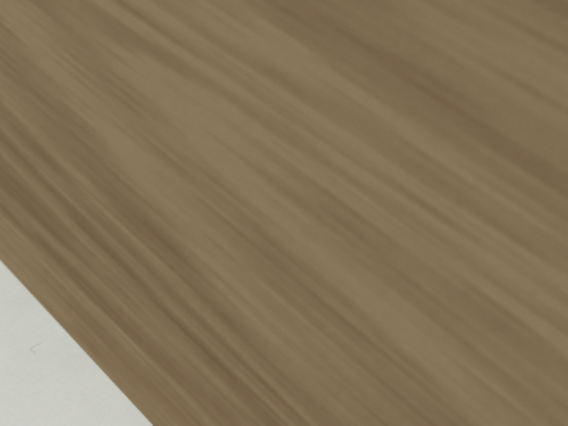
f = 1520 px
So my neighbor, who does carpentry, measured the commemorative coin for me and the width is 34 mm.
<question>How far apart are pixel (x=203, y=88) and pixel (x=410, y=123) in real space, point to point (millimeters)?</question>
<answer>Just about 64 mm.</answer>
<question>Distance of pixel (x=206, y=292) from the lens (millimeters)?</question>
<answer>It's roughly 310 mm from the lens.</answer>
